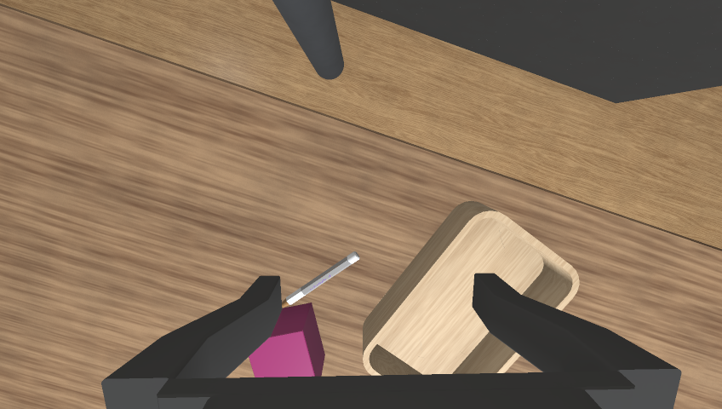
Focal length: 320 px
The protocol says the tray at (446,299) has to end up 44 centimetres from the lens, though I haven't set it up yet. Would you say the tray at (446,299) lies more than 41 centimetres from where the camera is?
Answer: no
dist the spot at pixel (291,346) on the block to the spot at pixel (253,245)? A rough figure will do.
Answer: 10 centimetres
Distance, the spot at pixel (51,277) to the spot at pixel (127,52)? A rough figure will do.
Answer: 24 centimetres
